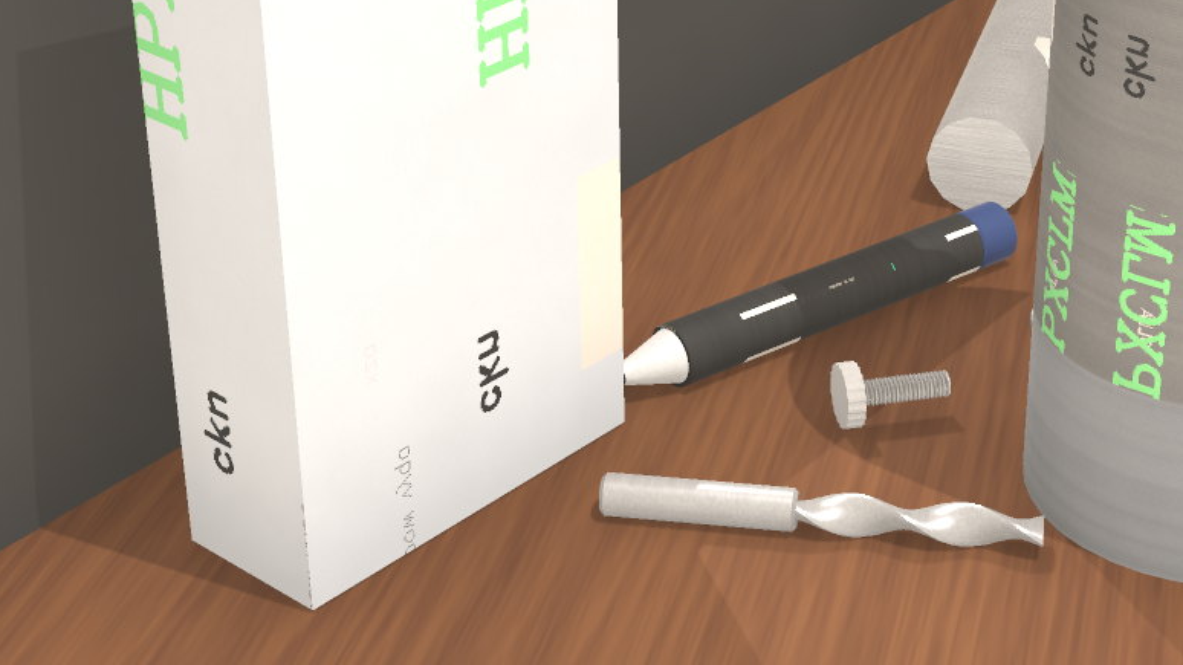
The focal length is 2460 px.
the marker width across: 1.4 cm
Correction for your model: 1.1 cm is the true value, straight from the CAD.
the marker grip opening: 1.1 cm
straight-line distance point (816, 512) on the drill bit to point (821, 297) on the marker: 6.2 cm
